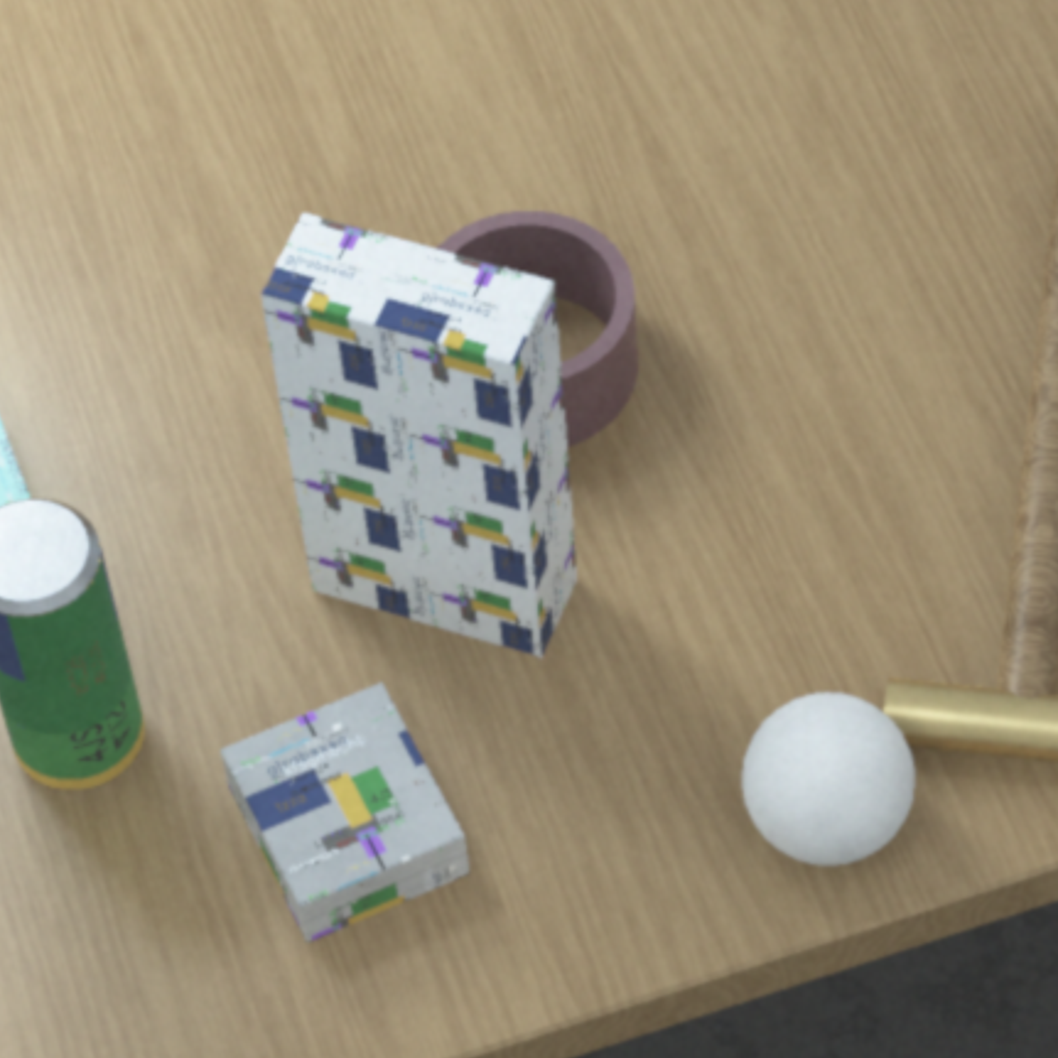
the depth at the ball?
1.57 metres

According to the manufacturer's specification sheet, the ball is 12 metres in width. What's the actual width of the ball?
That 12 metres doesn't fit this picture. I'd estimate 0.06 metres.

